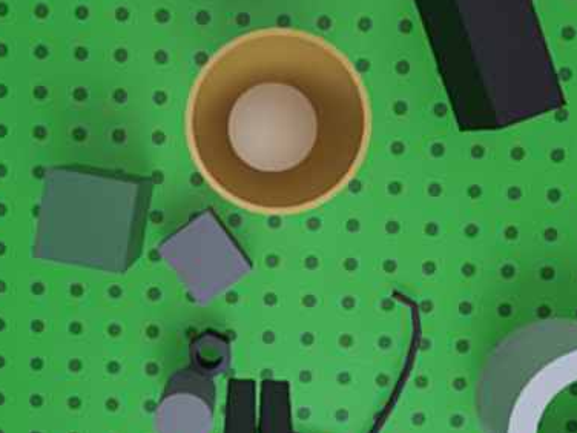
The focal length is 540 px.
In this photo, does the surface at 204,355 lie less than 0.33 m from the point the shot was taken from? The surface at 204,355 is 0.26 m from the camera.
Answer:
yes
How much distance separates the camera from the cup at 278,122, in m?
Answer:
around 0.24 m
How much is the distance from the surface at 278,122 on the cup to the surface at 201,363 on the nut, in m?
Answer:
around 0.12 m
